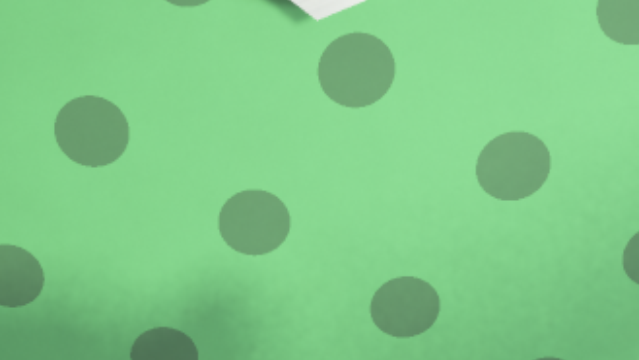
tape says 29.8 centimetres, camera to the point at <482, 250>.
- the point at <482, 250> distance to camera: 29.8 centimetres.
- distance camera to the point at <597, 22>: 27.2 centimetres.
